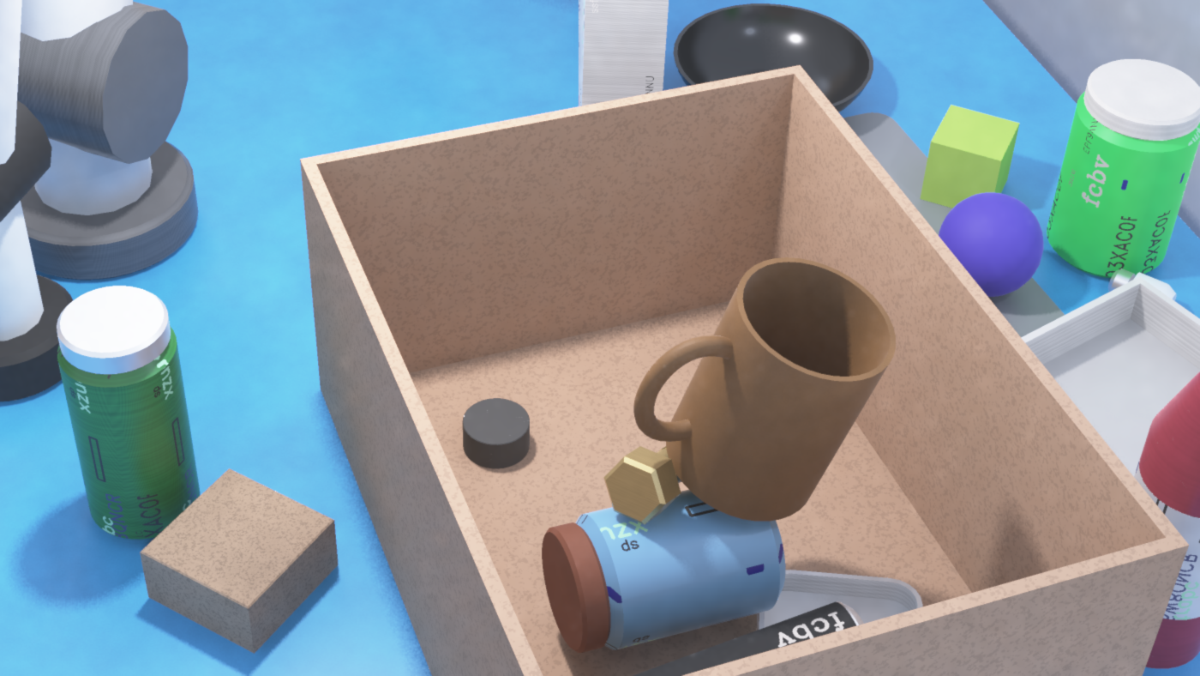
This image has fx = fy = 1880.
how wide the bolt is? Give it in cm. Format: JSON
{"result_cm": 3.8}

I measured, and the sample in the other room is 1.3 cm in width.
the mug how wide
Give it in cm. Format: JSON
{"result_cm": 9.1}

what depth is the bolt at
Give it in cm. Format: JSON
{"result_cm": 92.4}

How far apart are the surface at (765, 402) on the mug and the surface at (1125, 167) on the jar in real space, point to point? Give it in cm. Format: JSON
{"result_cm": 40.9}

